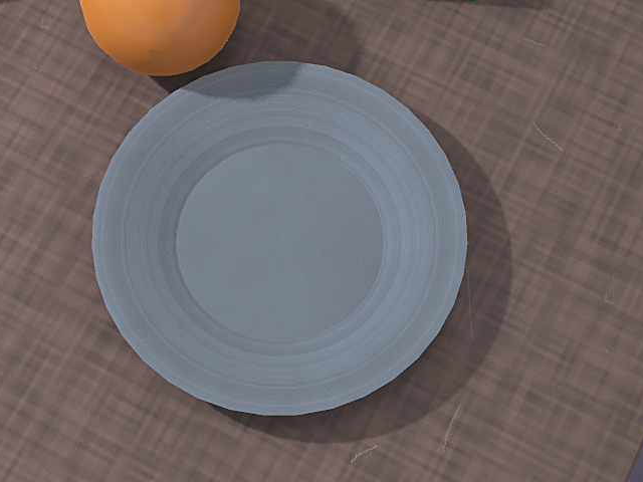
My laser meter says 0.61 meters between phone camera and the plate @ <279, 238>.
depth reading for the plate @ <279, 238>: 0.61 meters
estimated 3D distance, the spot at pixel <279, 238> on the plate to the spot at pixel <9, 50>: 0.17 meters
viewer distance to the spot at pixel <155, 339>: 0.58 meters
